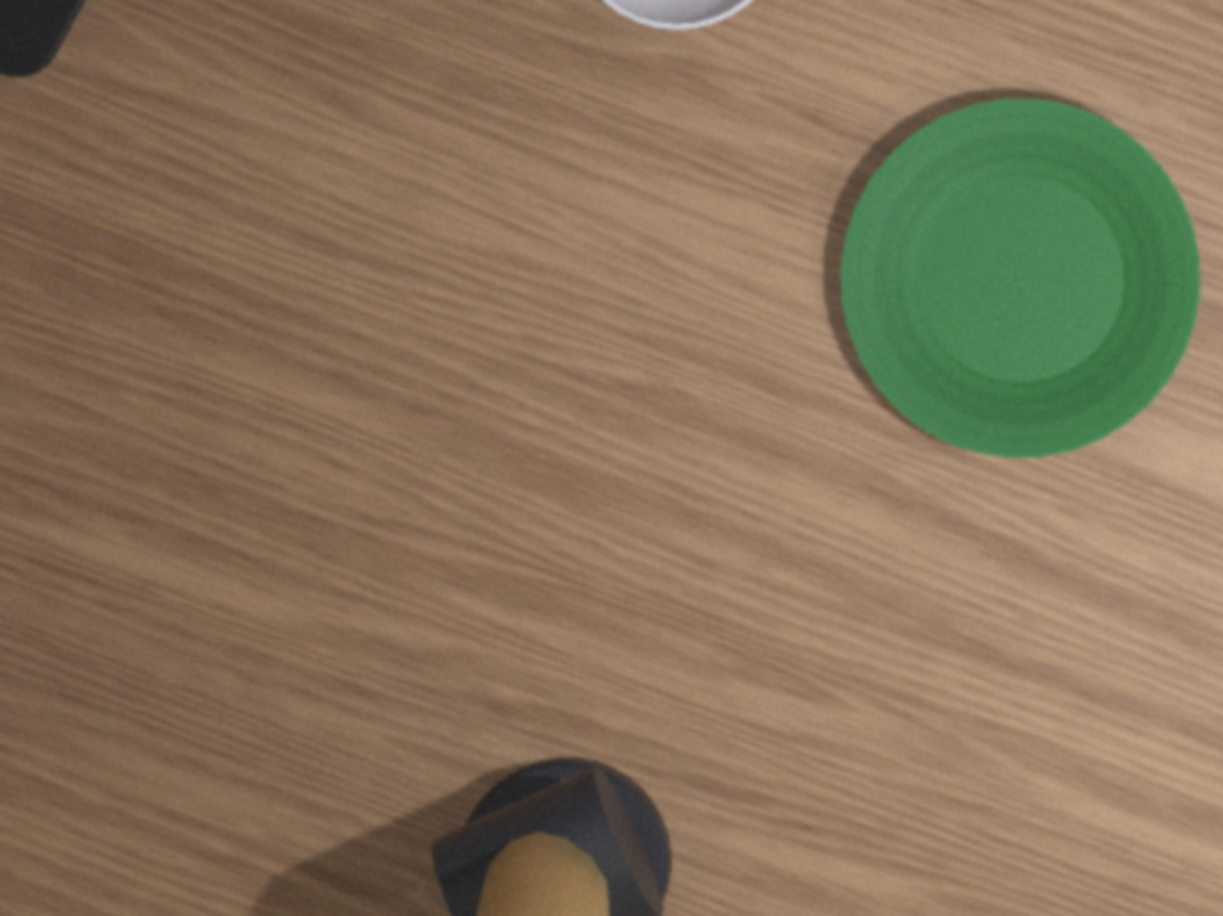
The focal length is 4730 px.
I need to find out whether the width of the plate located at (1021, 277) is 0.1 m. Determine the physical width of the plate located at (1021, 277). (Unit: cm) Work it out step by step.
Depth ≈ 280.5 cm
Edge pixels: (842, 277), (1198, 277)
Apparent span = 1198 - 842 = 356 px
Physical span = depth × apparent span / focal length = 280.5 × 356 / 4730 = 21.1 cm
